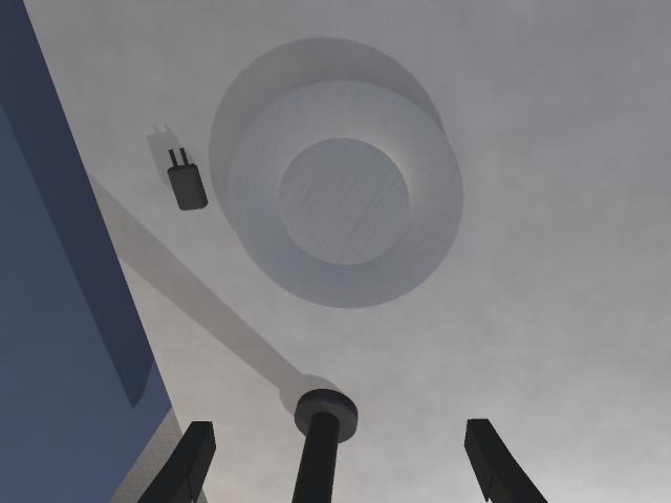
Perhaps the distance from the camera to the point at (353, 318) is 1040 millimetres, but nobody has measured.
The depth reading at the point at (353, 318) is 458 millimetres.
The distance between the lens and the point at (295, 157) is 378 millimetres.
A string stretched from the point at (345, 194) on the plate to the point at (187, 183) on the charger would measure 169 millimetres.
